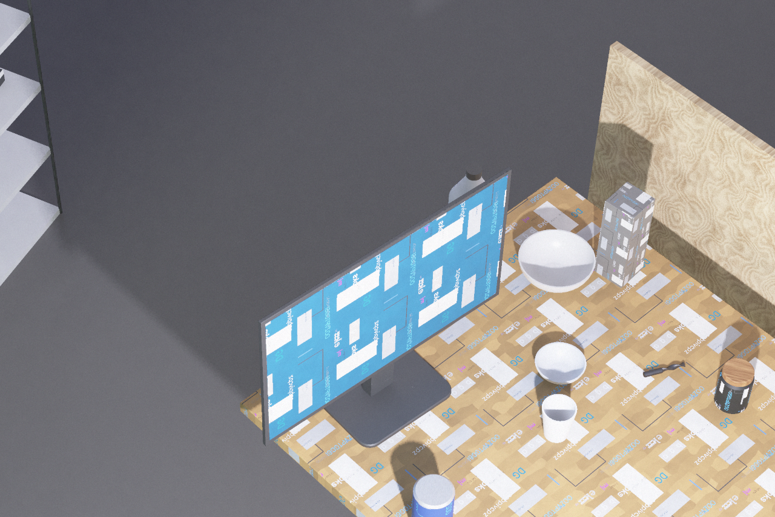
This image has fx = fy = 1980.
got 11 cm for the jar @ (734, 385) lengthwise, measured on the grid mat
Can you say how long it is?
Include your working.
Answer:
True size = 11.0 cm (given)
Answer: 11.0 cm
